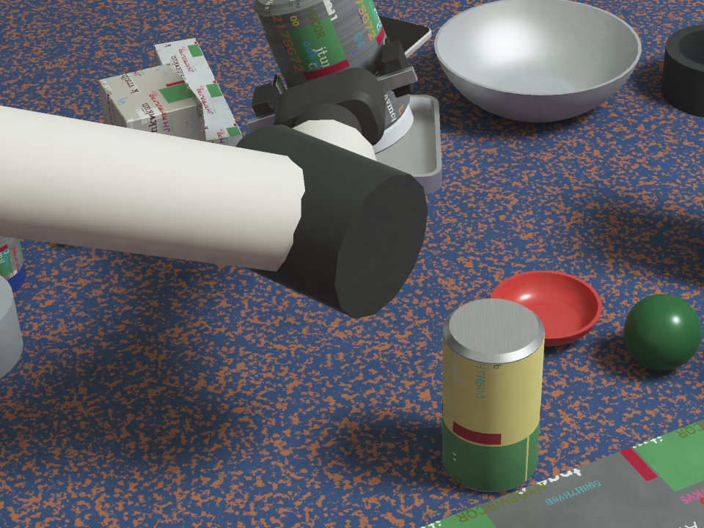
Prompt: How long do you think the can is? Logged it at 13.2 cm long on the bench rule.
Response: 13.2 cm

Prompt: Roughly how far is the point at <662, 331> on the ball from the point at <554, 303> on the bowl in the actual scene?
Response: around 11.8 cm

